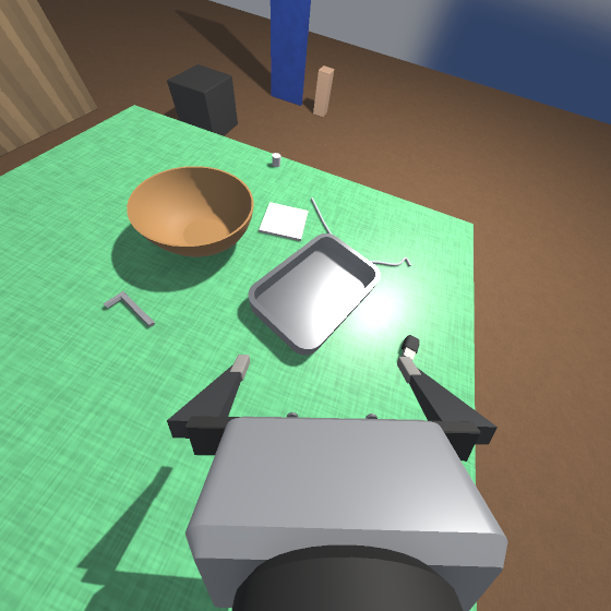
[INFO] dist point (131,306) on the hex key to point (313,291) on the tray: 24.8 centimetres
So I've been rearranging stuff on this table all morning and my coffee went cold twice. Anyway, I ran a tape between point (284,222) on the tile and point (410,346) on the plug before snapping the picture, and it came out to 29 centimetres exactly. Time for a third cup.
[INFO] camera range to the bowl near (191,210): 37.6 centimetres
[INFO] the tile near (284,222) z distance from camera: 39.8 centimetres
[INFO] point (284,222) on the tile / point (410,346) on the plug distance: 29 centimetres
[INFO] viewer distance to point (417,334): 33.1 centimetres
